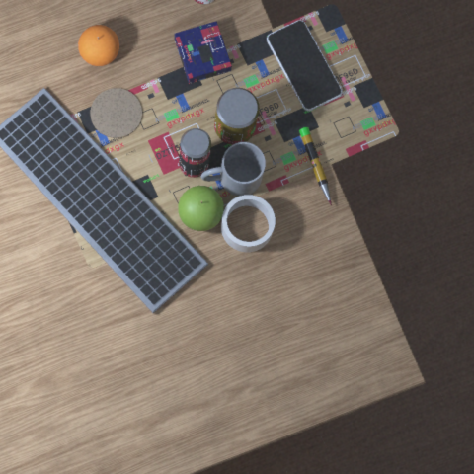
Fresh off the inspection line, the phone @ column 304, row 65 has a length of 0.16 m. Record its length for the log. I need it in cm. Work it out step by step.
Actual size = 16.0 cm (your figure)
There's nothing to calculate: the length is 16.0 cm.
